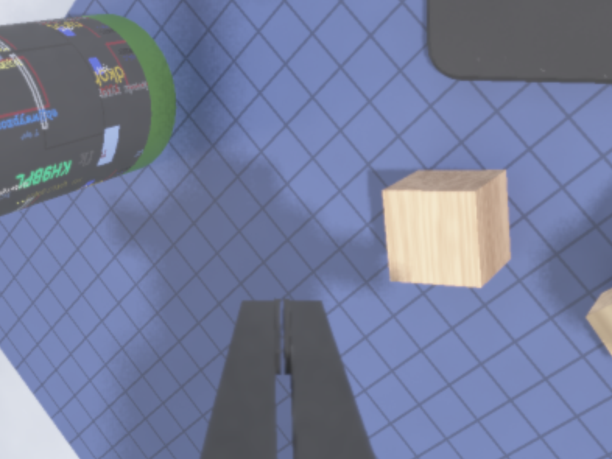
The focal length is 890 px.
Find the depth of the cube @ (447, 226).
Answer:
26 cm.
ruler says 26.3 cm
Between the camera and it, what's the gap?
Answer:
26.3 cm.
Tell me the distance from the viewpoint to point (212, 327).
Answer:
35.8 cm.
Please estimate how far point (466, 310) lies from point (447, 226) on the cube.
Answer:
4.8 cm.
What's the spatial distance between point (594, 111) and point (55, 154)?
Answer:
16.7 cm.
